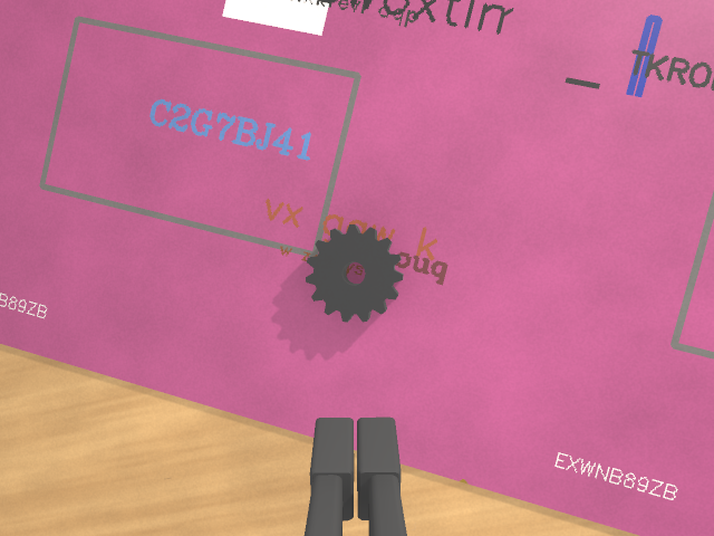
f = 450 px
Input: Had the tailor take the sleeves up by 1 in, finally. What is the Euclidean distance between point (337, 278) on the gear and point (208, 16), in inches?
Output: 3.7 in
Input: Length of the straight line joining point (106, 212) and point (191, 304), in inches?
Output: 1.7 in
